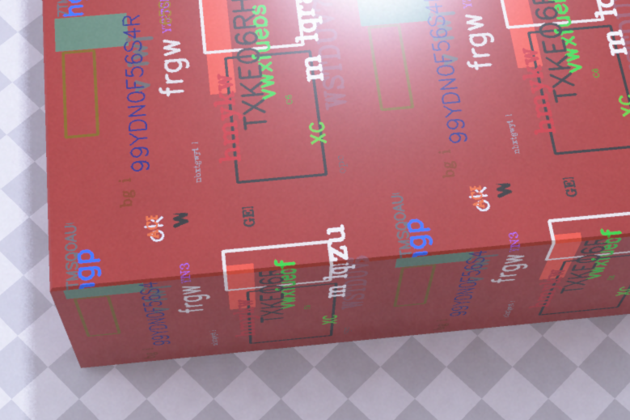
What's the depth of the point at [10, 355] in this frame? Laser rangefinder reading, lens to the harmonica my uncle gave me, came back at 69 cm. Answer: approximately 43.3 cm
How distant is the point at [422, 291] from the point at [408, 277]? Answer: approximately 1.4 cm
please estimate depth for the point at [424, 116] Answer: approximately 39.9 cm
